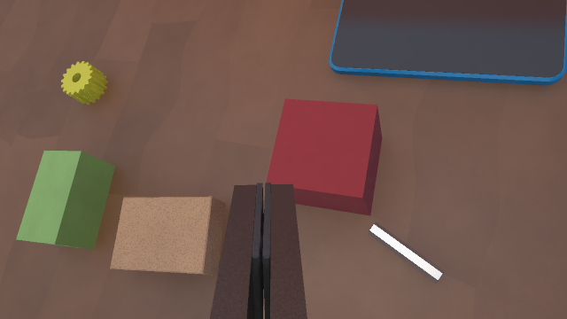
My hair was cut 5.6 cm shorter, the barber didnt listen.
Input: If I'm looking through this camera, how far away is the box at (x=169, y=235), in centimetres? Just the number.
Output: 26.2
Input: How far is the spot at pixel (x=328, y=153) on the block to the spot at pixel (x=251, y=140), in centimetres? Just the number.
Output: 9.3
